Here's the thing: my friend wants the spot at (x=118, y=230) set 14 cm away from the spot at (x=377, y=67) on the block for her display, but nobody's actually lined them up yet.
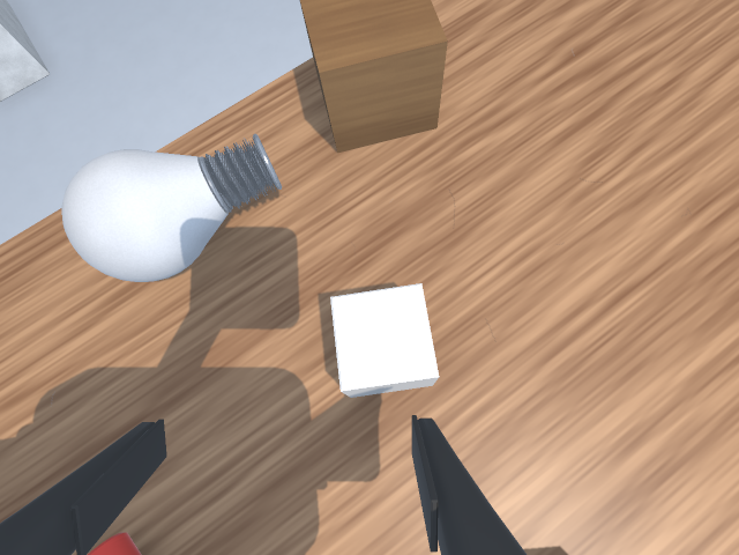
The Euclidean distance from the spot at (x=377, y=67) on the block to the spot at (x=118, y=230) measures 11.6 cm.
